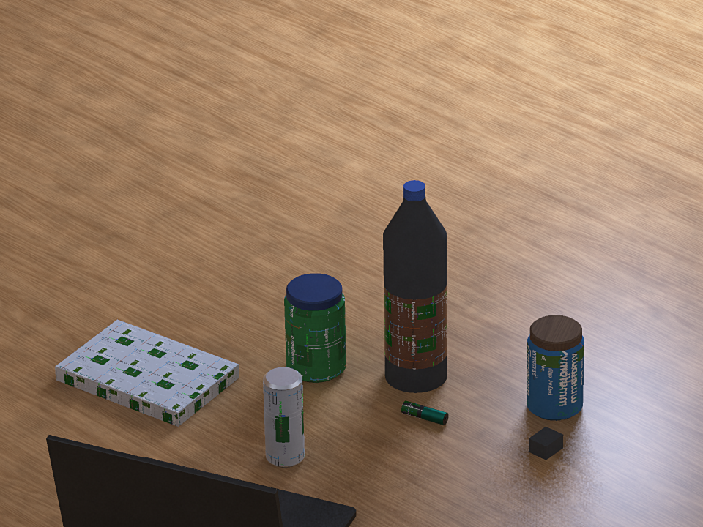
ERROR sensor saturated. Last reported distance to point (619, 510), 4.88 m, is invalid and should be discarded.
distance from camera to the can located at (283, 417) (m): 4.83
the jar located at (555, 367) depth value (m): 4.91
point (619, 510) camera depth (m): 4.78
